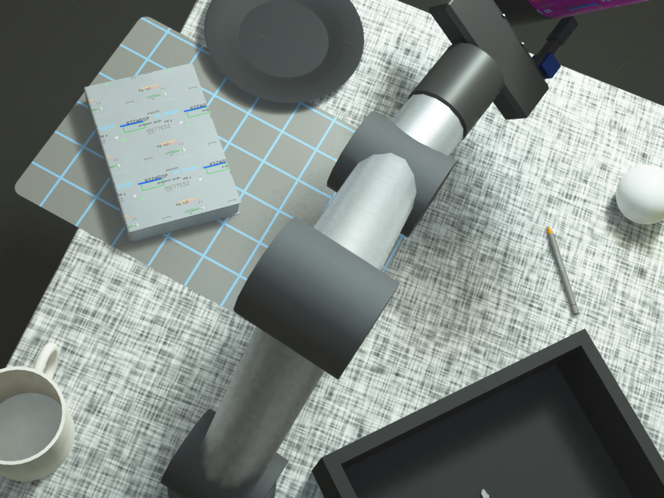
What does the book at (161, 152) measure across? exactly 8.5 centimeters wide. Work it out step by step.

Actual span = 8.5 cm (from the question)
Answer: 8.5 cm
